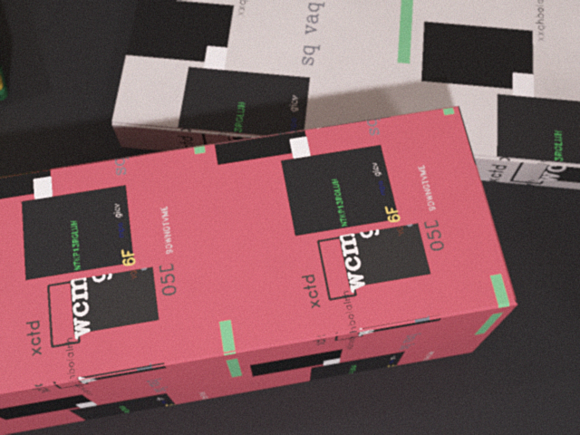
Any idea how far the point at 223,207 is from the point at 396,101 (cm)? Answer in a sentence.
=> My estimate is 10.8 cm.
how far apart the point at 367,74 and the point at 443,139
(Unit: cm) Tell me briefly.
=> Just about 7.7 cm.
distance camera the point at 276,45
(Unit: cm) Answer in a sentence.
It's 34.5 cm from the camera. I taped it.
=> It's 34.5 cm.
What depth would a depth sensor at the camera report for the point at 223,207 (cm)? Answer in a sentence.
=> The camera is 26.3 cm from the point at 223,207.
